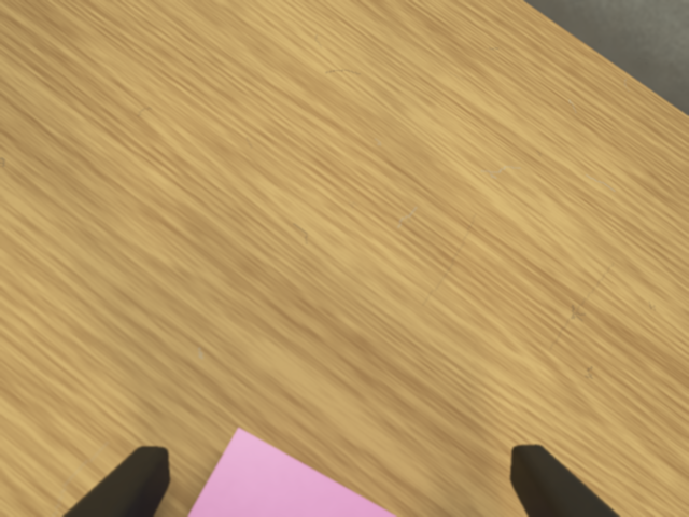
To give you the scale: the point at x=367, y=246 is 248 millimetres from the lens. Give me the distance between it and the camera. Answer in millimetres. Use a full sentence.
Measured from the camera, the point at x=367, y=246 is 248 millimetres away.
